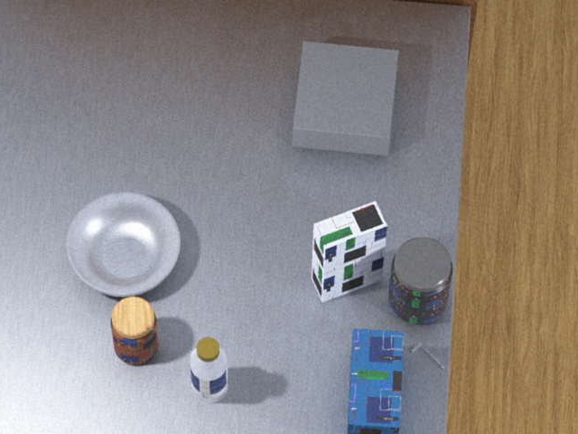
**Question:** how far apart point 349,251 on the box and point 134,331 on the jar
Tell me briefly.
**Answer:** Looks like 0.3 meters.

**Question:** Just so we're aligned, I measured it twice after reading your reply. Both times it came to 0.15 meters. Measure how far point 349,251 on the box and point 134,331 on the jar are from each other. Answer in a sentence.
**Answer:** It comes to 0.15 meters.

